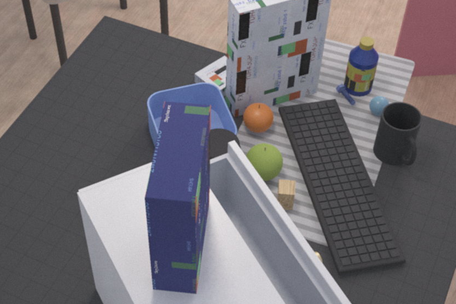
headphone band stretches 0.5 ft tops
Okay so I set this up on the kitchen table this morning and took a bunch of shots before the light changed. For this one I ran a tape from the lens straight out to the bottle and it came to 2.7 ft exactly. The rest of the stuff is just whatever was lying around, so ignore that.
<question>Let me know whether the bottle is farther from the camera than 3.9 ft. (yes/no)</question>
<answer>No</answer>
